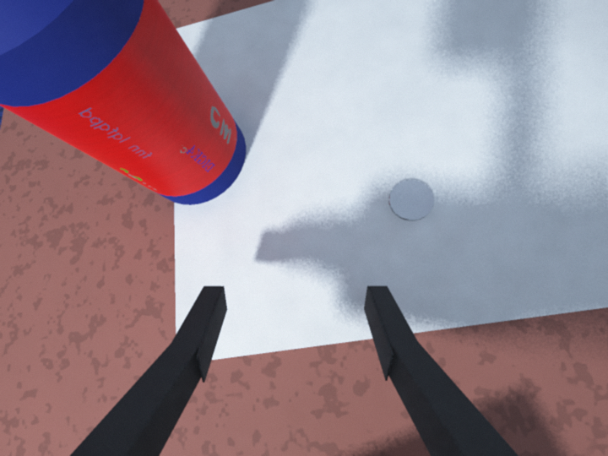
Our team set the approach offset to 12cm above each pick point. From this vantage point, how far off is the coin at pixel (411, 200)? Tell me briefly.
The camera is 15cm from the coin at pixel (411, 200).
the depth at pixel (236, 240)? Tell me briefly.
Estimated at 16cm.
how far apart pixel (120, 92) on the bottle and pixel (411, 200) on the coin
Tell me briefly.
Around 13cm.
